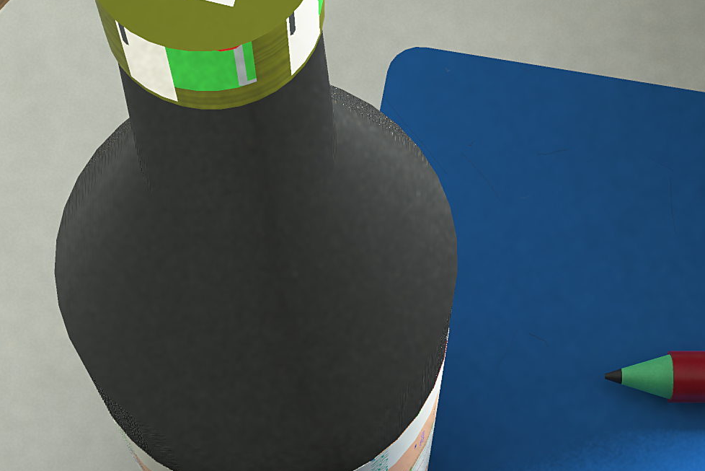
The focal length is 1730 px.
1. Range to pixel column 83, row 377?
about 0.512 m
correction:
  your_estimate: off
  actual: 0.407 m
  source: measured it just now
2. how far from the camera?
0.407 m
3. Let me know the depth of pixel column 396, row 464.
about 0.296 m
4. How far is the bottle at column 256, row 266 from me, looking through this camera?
about 0.221 m
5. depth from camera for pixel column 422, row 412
about 0.285 m
